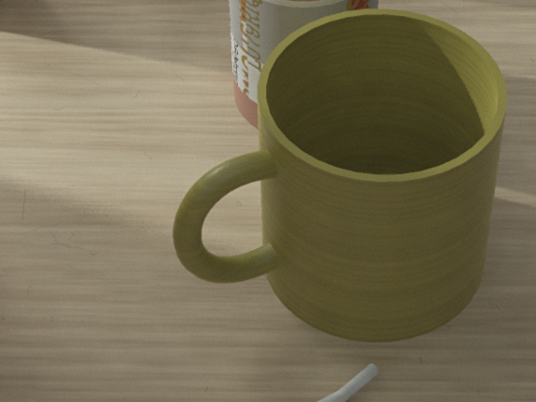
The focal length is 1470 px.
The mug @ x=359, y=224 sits 19 inches from the camera.
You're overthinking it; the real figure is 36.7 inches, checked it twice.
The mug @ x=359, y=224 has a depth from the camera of 36.7 inches.
